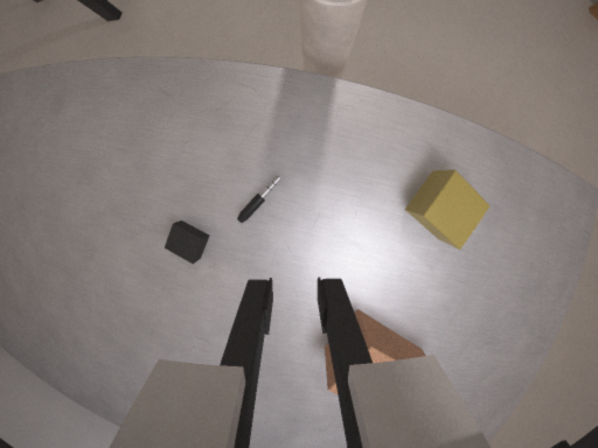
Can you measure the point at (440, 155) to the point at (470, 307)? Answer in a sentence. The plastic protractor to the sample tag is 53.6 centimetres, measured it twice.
The segment joining the point at (440, 155) and the point at (470, 307) has a length of 20.4 centimetres.

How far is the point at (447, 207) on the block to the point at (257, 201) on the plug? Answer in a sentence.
The vector from the point at (447, 207) on the block to the point at (257, 201) on the plug has a length of 19.4 centimetres.

